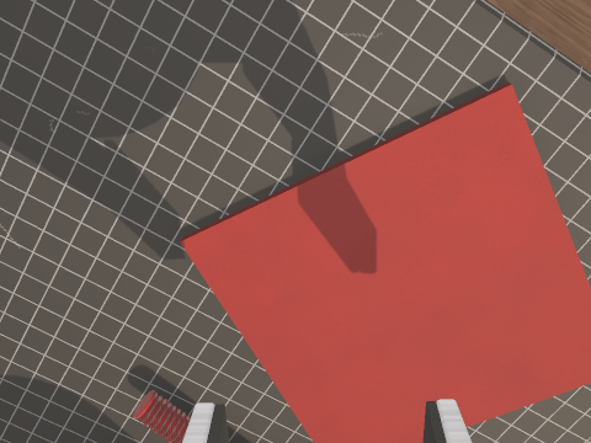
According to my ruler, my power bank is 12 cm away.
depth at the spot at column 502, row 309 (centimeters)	16
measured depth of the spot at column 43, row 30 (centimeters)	14
